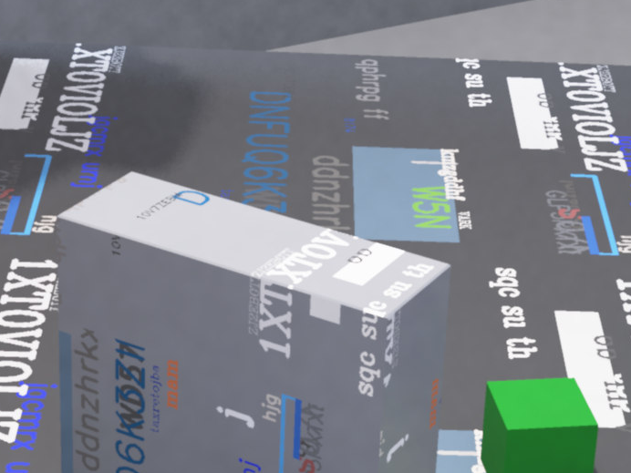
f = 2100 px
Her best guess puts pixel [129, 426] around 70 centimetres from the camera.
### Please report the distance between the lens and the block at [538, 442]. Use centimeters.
105.1 centimetres

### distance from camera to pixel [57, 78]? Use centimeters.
155.4 centimetres

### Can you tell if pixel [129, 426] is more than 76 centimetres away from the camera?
yes

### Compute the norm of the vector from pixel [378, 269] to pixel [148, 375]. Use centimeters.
11.7 centimetres

